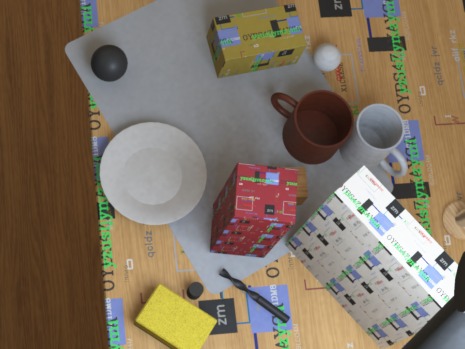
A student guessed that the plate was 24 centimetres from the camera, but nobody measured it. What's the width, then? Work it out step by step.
Depth ≈ 157.5 cm
Endpoints: (100, 173), (206, 173)
Size in the image = 206 - 100 = 106 px
Focal length ≈ 1140 px
Actual size = depth · size in the image / focal length = 157.5 · 106 / 1140 = 14.6 cm
